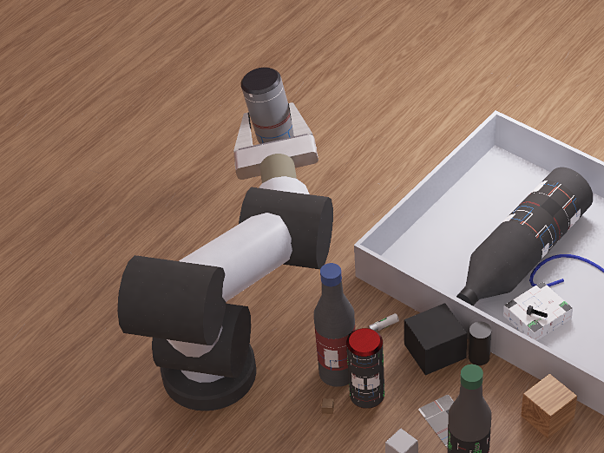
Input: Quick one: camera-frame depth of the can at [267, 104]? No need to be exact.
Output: ~221 centimetres
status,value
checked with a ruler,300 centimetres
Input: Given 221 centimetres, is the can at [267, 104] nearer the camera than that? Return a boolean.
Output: false
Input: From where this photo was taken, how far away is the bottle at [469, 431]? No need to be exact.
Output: ~255 centimetres
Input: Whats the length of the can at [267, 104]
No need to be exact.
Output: ~16 centimetres
